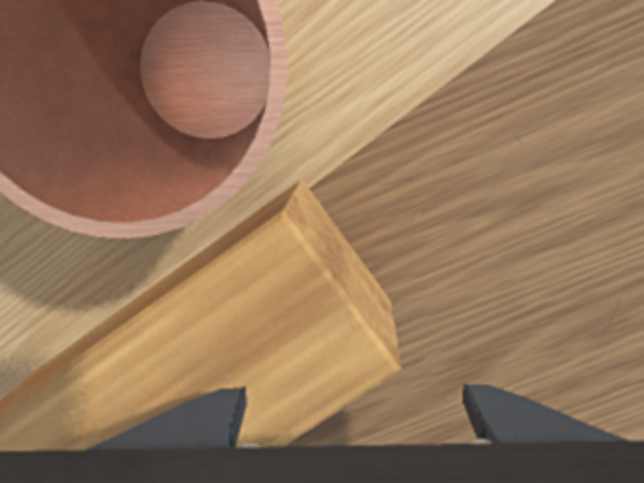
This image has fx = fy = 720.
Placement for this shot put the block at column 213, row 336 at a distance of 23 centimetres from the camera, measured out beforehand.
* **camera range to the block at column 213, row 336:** 23 centimetres
